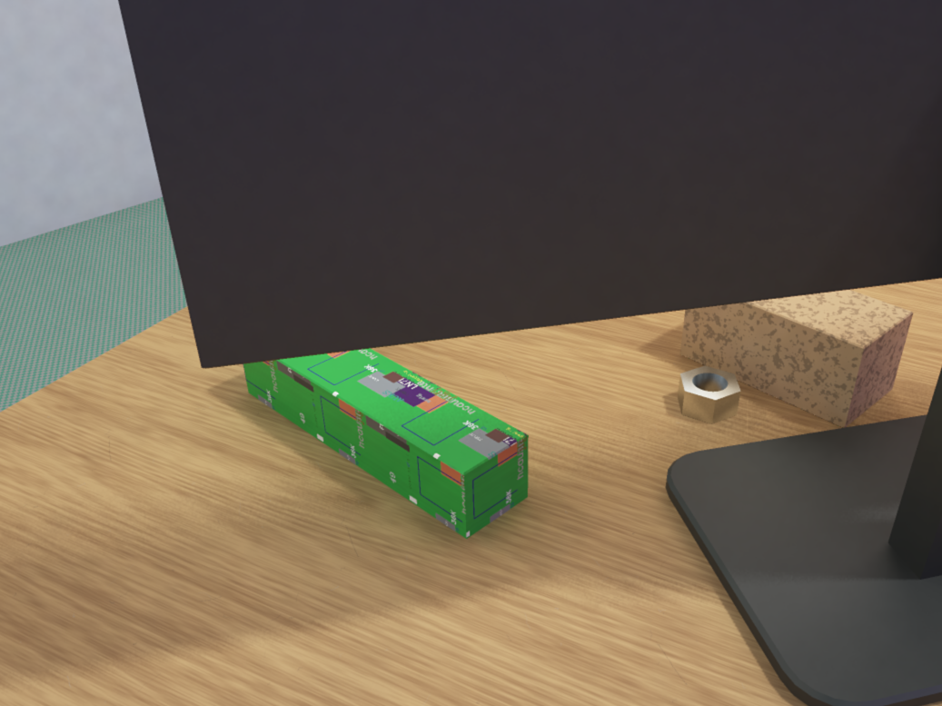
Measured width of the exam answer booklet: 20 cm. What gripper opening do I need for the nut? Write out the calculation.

Distance from the camera ≈ 52.0 cm
Opposite edges: (678, 390), (738, 399)
Size in the image = √((738 - 678)² + (399 - 390)²) = 61 px
Focal length ≈ 910 px
True size = distance from the camera · size in the image / focal length = 52.0 · 61 / 910 = 3.5 cm
